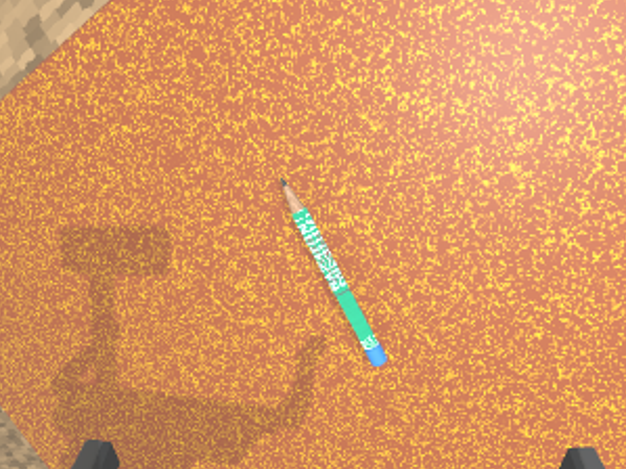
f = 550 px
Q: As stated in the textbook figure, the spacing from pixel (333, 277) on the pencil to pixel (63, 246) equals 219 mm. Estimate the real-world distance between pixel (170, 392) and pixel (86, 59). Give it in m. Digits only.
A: 0.242
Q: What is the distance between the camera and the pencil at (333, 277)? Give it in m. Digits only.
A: 0.303
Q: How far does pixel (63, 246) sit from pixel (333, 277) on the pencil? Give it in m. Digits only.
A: 0.219
